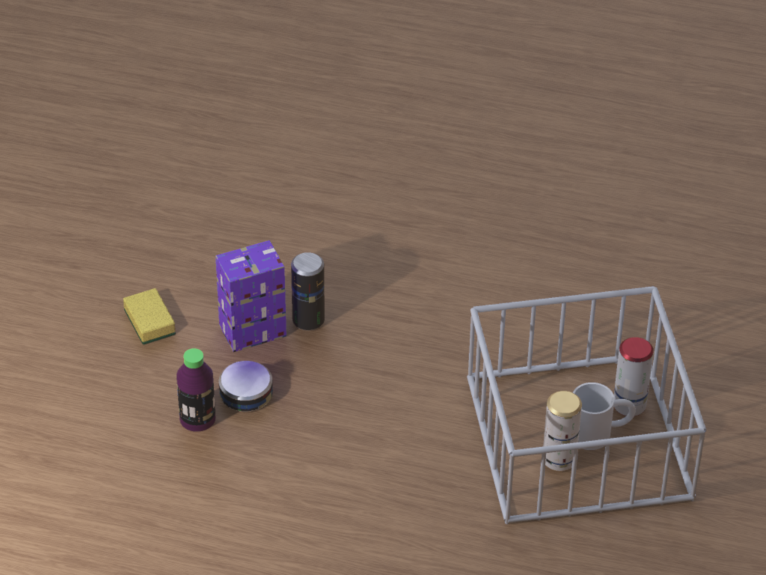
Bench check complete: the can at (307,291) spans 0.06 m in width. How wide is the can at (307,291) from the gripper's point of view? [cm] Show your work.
Actual span ≈ 6.0 cm, as given
So the width is 6.0 cm.
